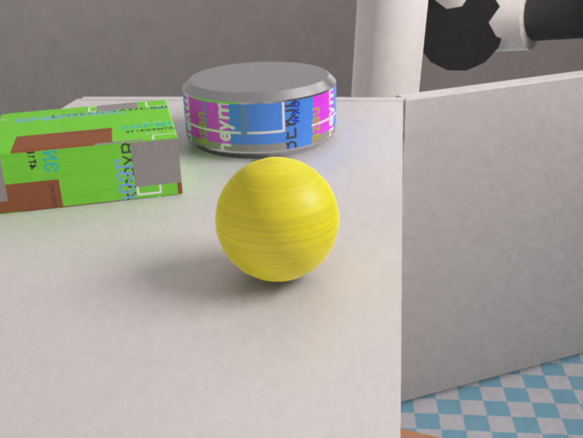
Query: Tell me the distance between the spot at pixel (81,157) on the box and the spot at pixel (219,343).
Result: 14 cm
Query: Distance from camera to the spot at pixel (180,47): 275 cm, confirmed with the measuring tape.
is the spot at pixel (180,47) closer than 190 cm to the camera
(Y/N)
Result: N
